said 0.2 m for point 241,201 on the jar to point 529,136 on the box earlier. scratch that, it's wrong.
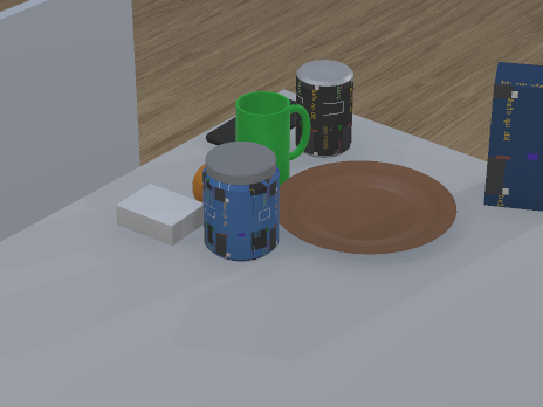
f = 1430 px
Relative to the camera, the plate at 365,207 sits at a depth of 1.8 m.
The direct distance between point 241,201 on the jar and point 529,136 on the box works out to 0.4 m.
